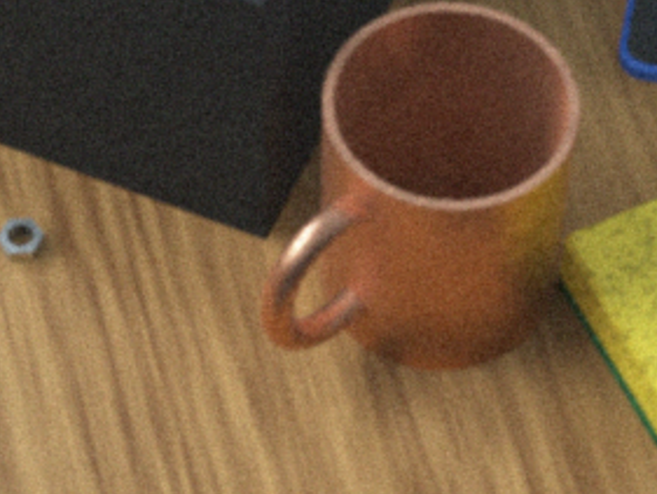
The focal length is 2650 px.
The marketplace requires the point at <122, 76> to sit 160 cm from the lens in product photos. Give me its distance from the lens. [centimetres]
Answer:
81.9
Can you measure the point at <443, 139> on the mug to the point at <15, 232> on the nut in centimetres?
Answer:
14.1
